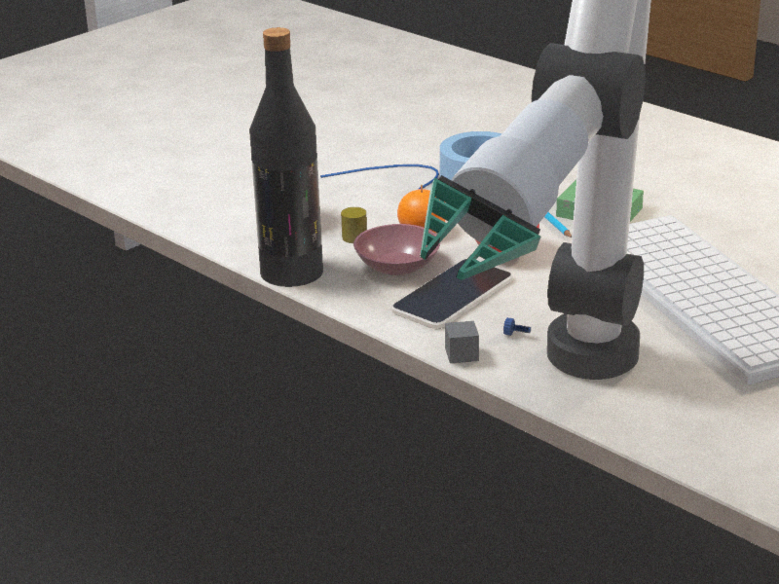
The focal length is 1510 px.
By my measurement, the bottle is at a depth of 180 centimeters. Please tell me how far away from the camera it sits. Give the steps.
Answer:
Depth = 180.0 cm (as stated)
So the depth is 180.0 cm.
